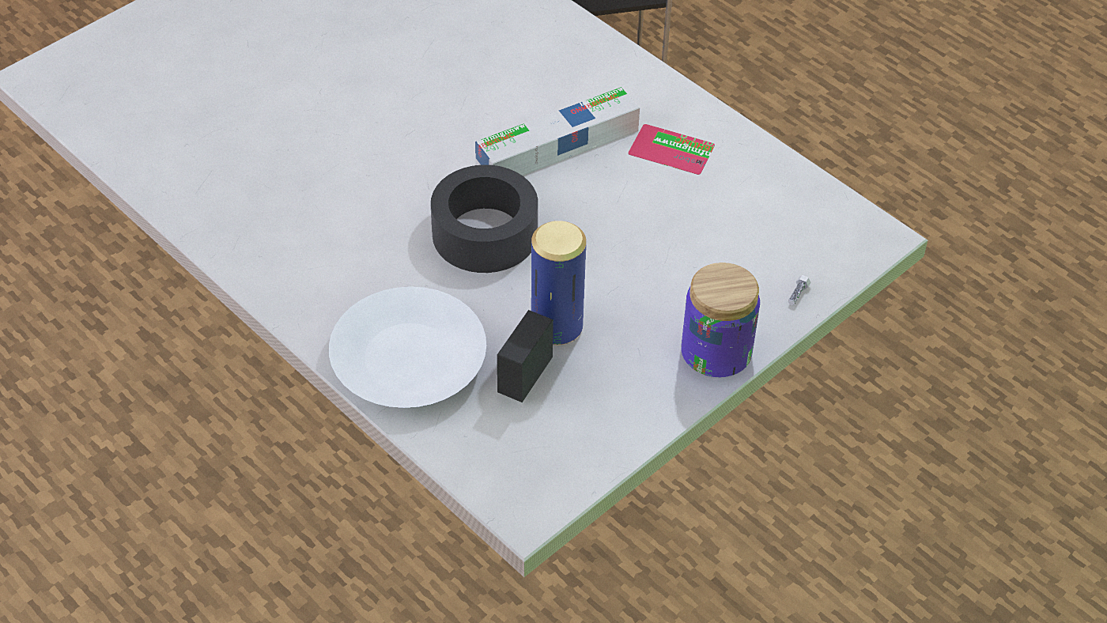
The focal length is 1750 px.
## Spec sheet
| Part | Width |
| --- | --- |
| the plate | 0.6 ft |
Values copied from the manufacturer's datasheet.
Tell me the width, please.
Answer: 0.6 ft
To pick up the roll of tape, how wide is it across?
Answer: 0.4 ft
